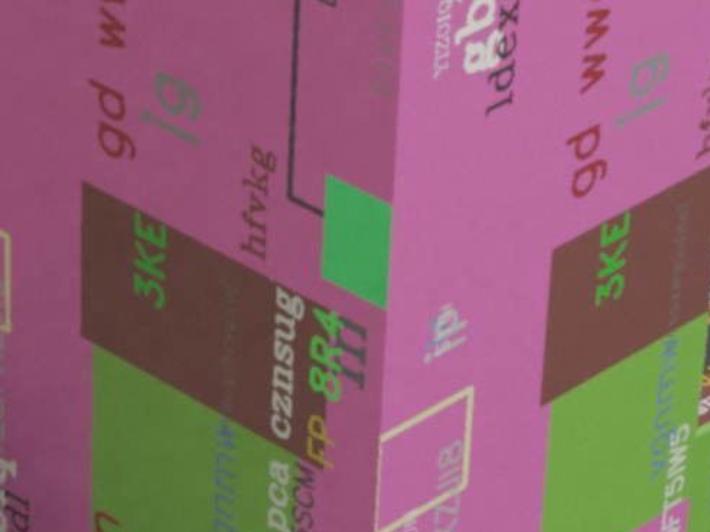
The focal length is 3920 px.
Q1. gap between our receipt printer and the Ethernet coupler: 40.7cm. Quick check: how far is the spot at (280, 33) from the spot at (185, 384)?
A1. Approximately 5.5cm

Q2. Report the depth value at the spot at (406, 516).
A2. Approximately 46.9cm

